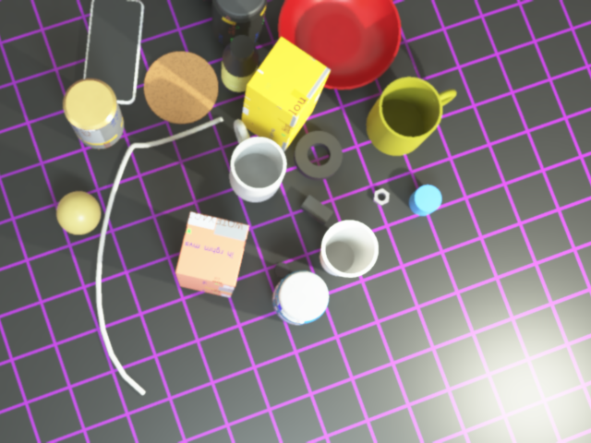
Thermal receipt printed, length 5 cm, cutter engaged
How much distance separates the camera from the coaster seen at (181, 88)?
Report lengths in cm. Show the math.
Physical size ≈ 10.0 cm
Opposite edges: (144, 87), (217, 87)
Size in pixels = 217 - 144 = 73 px
Focal length ≈ 990 px
Distance from the camera = focal length * physical size / size in pixels = 990 * 10.0 / 73 = 135.6 cm
